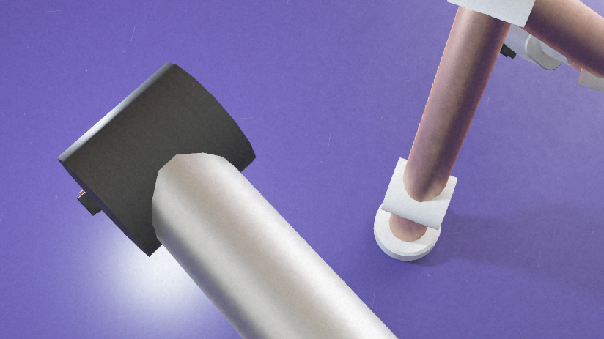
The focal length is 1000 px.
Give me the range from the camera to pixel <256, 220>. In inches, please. 29.4
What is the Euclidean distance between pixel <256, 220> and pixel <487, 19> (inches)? 12.2
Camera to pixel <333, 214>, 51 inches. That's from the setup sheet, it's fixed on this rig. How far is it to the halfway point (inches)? 25.5
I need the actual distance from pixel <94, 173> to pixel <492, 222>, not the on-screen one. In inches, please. 27.2
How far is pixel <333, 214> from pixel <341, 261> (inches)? 2.4
